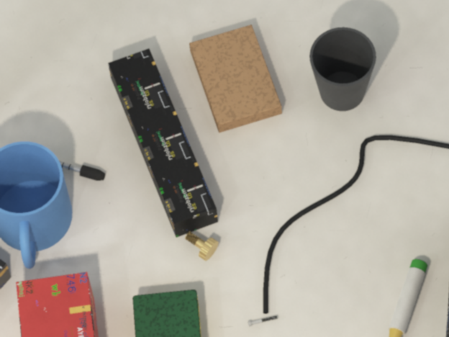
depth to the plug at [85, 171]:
231 cm
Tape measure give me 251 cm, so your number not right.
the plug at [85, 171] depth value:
251 cm
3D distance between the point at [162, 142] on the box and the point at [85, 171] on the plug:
10 cm
